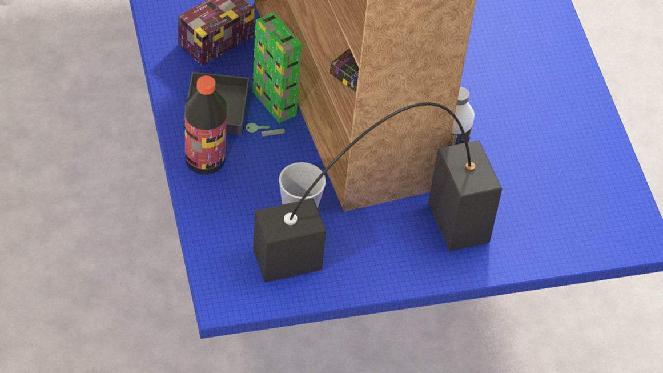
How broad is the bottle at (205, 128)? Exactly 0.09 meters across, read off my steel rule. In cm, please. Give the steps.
Physical size = 9.0 cm (as stated)
Answer: 9.0 cm
